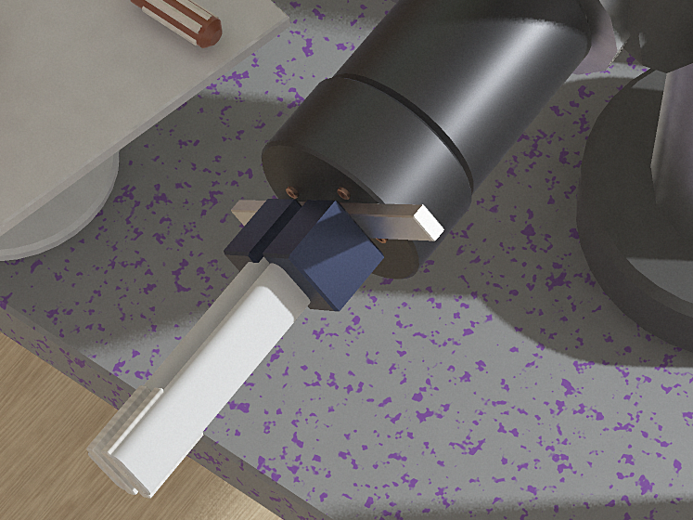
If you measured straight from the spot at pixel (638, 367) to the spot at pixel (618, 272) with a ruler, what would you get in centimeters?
About 4.2 cm, straight-line.
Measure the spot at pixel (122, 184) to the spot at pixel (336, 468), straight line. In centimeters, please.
They're about 16.5 cm apart.
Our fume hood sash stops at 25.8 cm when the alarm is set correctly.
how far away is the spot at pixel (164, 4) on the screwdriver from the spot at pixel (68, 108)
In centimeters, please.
About 5.8 cm.
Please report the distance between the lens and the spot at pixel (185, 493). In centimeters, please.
Around 211.7 cm.
